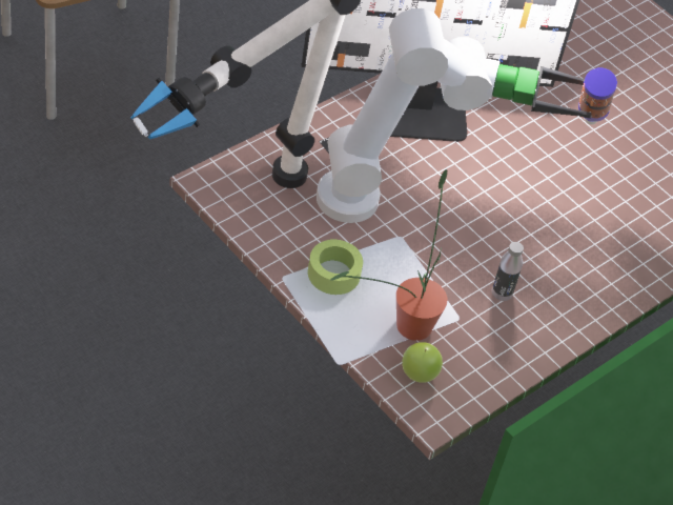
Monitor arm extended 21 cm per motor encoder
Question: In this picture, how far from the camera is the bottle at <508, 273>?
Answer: Approx. 350 cm

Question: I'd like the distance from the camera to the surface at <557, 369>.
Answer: Approx. 347 cm

